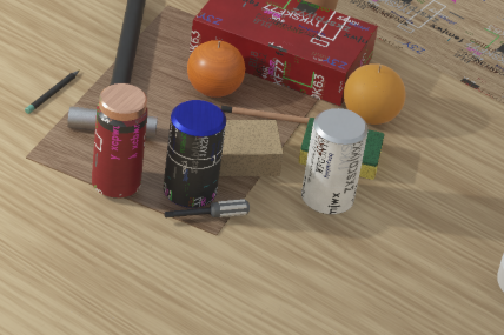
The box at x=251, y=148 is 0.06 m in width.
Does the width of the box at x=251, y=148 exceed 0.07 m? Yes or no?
No.

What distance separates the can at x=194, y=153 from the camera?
1.72 m.

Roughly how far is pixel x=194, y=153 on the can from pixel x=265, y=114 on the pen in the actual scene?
0.18 m.

